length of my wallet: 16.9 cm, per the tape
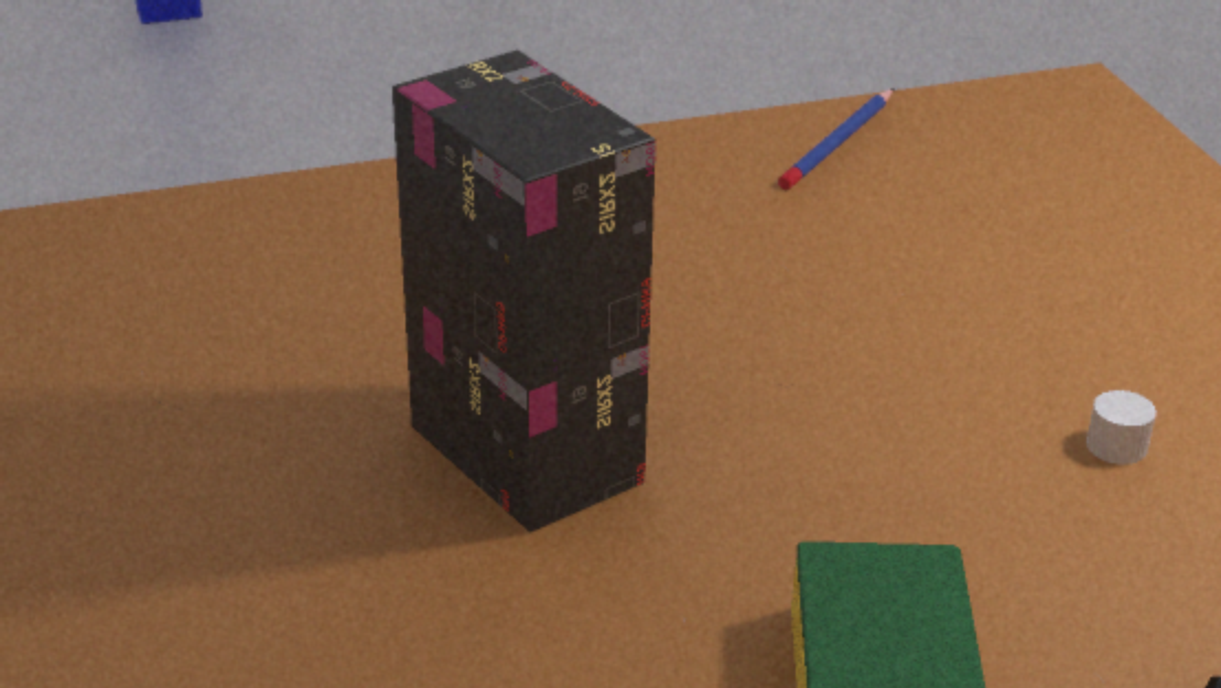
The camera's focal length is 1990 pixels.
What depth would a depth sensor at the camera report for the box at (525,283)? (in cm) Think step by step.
Physical size ~ 19.7 cm
Edges: (520, 53), (547, 524)
Size in the image = sqrt((547 - 520)**2 + (524 - 53)**2) = 472 px
Depth = focal length * physical size / size in the image = 1990 * 19.7 / 472 = 83.1 cm
